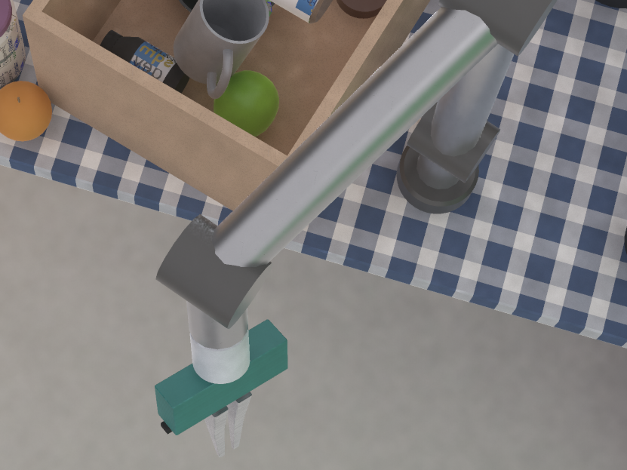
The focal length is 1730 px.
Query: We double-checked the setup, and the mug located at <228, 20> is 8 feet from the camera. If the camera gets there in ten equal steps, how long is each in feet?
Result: That would be 0.8 feet.
